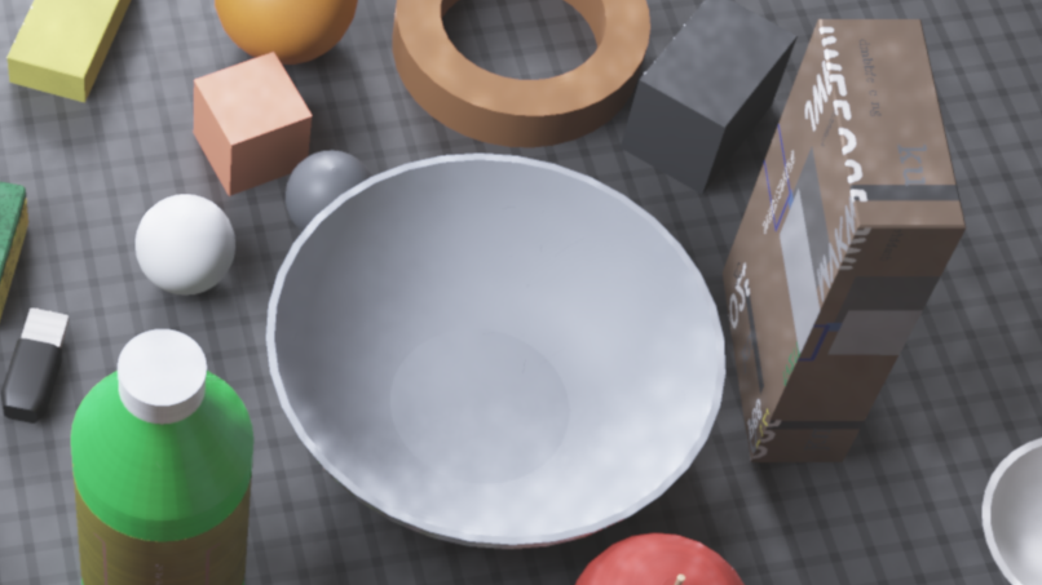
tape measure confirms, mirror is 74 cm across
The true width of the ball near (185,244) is 4 cm.
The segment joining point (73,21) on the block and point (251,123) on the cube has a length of 11 cm.
